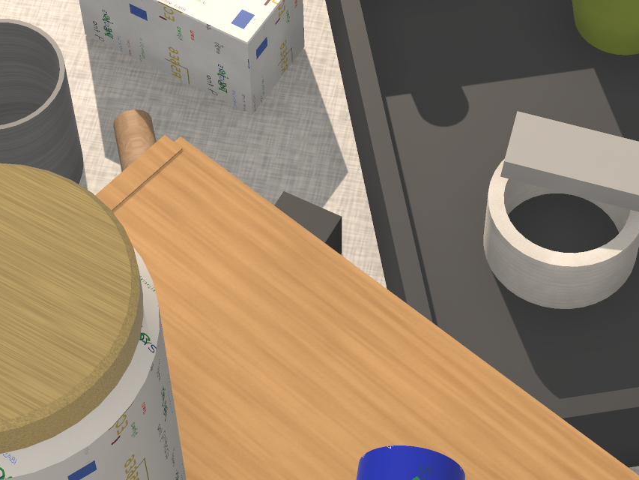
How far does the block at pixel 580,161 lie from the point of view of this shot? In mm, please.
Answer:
About 1156 millimeters.
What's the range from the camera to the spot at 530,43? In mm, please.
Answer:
About 1297 millimeters.
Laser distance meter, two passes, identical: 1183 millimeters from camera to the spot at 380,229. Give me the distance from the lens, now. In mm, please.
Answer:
1183 millimeters.
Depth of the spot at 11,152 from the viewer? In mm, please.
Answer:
About 1166 millimeters.
